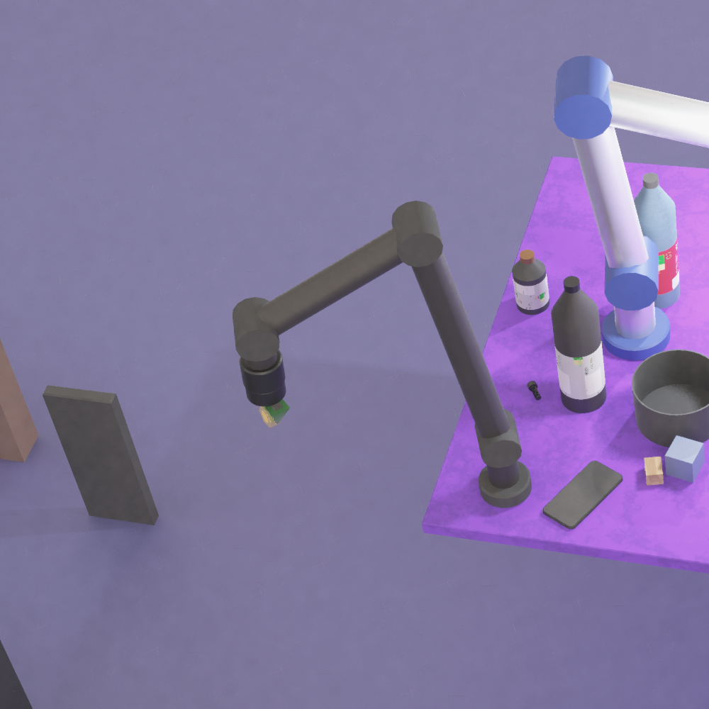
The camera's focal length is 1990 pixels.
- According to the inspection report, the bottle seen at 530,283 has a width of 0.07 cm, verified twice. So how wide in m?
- 0.07 cm can't be right. It looks like about 0.07 metres.
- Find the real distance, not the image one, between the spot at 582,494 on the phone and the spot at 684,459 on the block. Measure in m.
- 0.2 metres.
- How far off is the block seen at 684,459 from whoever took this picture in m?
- 3.65 metres.
